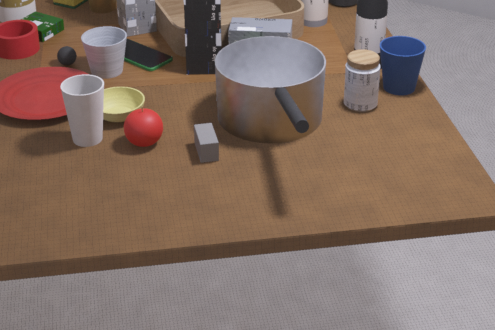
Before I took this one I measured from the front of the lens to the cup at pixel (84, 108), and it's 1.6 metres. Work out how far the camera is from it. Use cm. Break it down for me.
Distance from the camera ≈ 160.0 cm (given)
So the depth is 160.0 cm.
